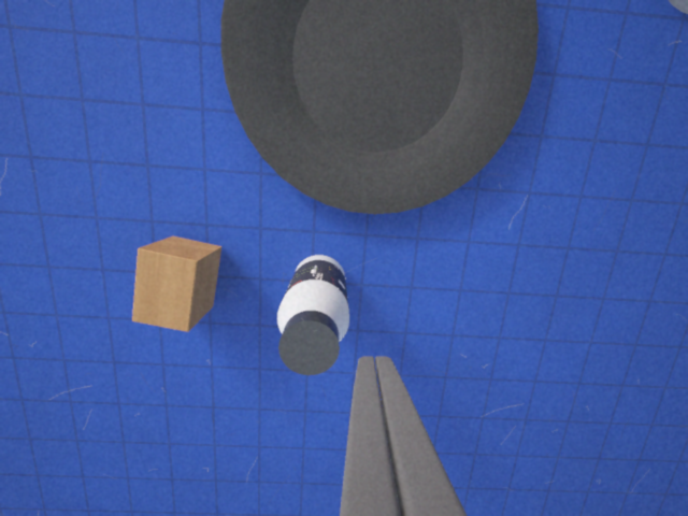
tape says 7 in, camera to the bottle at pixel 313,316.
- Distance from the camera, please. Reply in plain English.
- Depth: 7 in.
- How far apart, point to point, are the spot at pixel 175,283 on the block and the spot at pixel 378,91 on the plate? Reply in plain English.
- I get 8.7 in.
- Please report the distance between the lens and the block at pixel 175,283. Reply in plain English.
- Depth: 9.4 in.
